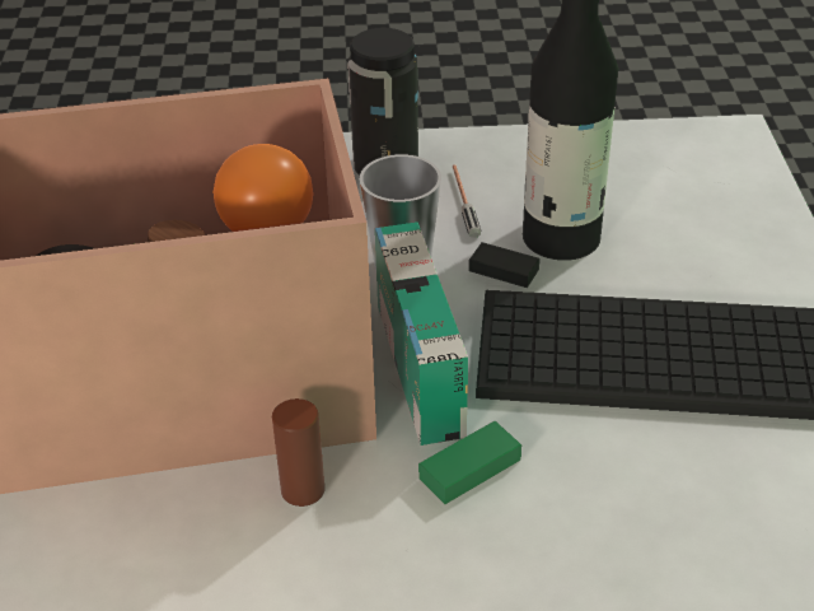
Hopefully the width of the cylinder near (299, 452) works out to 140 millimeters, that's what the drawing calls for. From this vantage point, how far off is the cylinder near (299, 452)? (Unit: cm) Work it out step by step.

True size ≈ 3.3 cm
Edge pixels: (276, 454), (321, 450)
Apparent size = √((321 − 276)² + (454 − 450)²) = 45 px
Focal length ≈ 1260 px
Depth = focal length × true size ÷ apparent size = 1260 × 3.3 ÷ 45 = 92.4 cm
